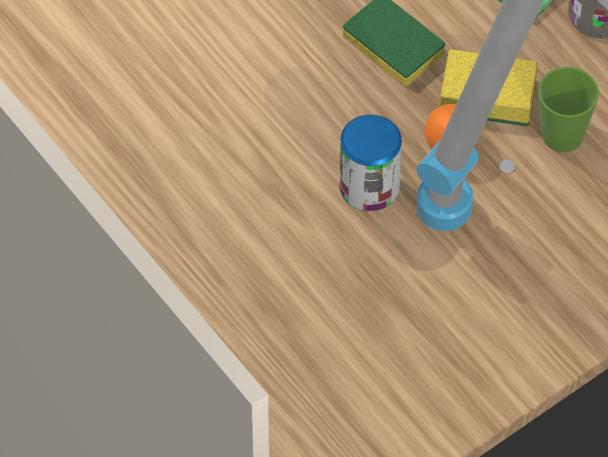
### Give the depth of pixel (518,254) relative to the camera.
I'd say 3.63 m.

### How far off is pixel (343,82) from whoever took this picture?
Maybe 3.76 m.

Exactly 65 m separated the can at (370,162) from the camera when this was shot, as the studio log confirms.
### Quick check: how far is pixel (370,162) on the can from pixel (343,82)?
Somewhere around 0.22 m.

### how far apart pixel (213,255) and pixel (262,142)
The distance is about 0.17 m.

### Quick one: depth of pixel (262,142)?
I'd estimate 3.71 m.

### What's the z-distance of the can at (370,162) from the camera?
That 65 m doesn't fit this picture. I'd estimate 3.57 m.

